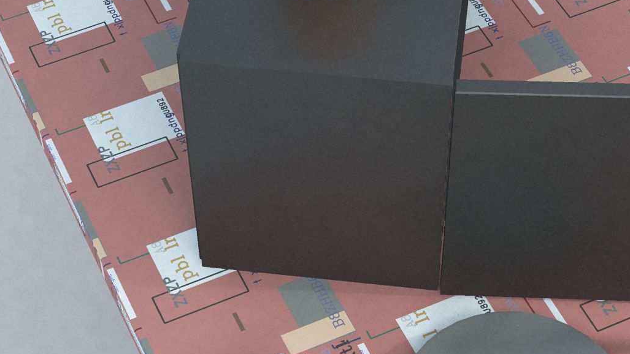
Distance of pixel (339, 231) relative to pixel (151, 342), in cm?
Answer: 18 cm.
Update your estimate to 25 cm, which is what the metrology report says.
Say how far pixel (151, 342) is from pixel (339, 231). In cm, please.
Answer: 25 cm.
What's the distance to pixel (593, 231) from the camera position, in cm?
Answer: 188 cm.
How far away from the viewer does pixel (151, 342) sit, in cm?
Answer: 196 cm.
